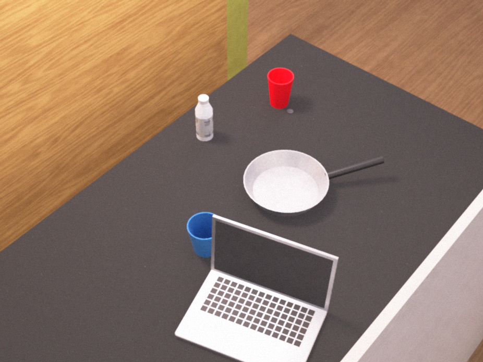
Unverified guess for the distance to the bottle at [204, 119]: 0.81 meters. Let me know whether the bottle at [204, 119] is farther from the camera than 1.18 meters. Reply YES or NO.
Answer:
YES
